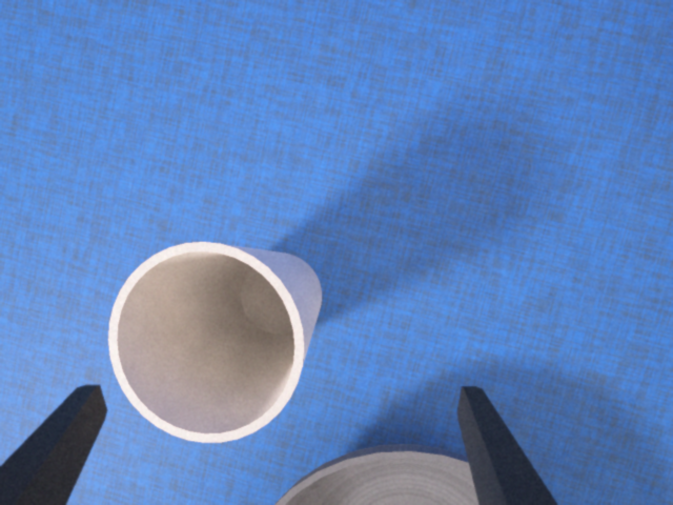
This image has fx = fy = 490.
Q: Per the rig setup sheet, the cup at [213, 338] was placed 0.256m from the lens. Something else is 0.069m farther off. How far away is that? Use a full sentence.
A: Going by the figure you gave, it's 0.325m.
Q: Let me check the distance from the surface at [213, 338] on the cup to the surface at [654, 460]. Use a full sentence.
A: The 3D distance between the surface at [213, 338] on the cup and the surface at [654, 460] comes to 0.261m.
